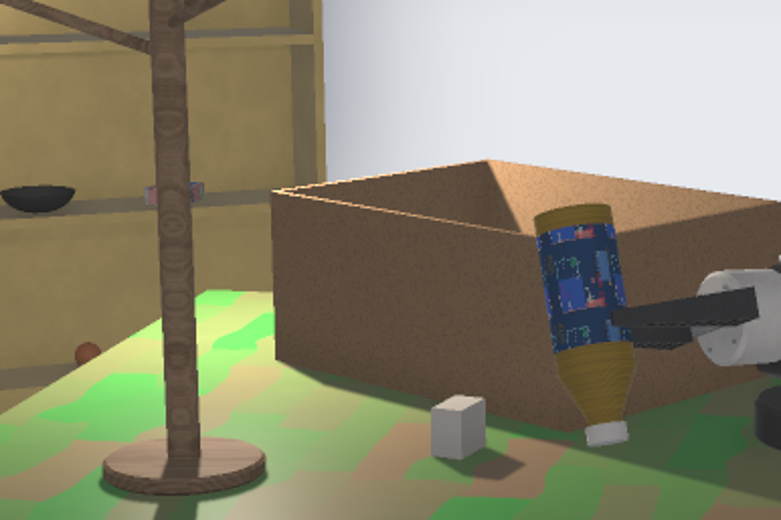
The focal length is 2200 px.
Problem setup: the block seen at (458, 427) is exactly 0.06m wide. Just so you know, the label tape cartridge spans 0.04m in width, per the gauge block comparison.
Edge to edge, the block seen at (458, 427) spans 0.06m.
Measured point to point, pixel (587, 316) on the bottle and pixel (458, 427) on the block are 0.38m apart.
